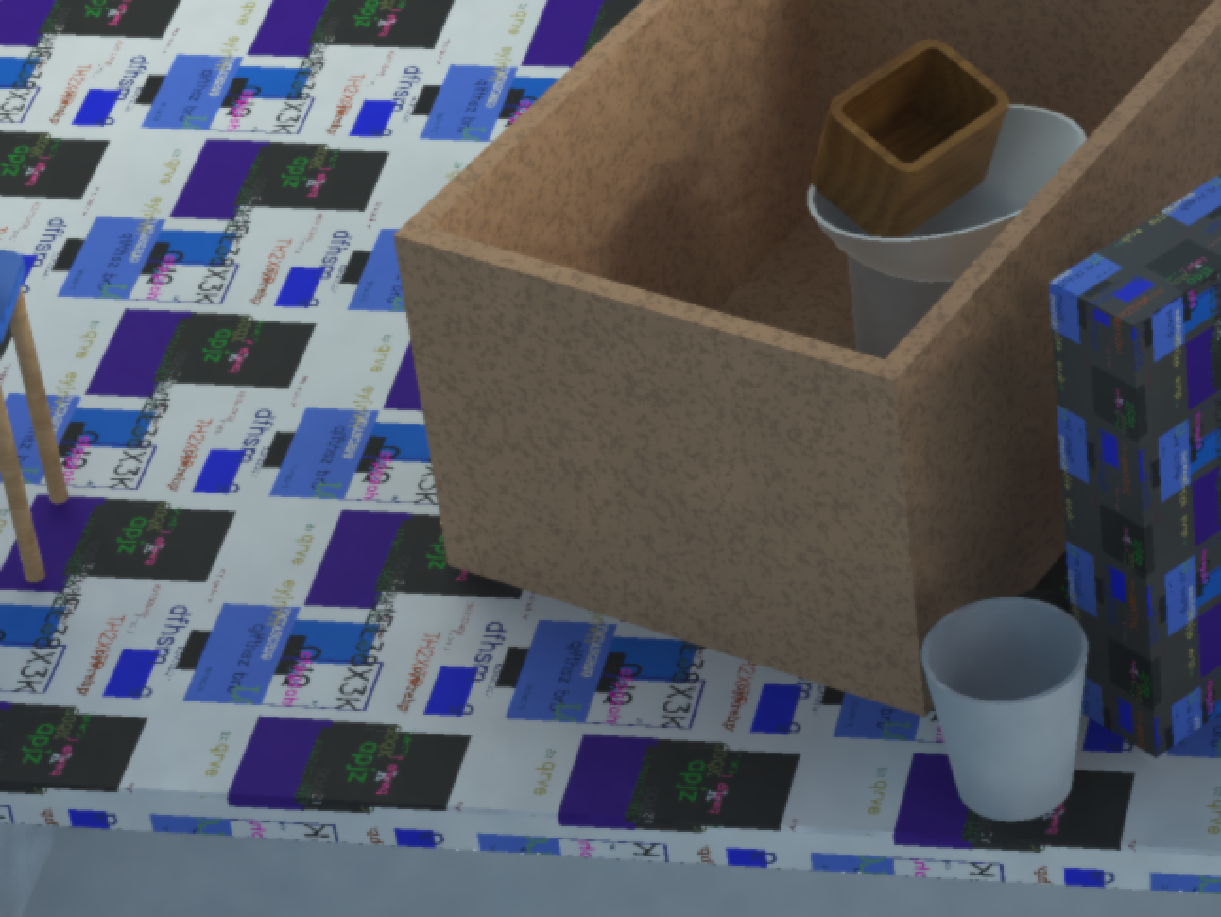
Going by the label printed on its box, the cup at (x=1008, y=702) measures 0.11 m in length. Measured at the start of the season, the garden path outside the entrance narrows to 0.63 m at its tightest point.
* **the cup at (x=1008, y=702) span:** 0.11 m
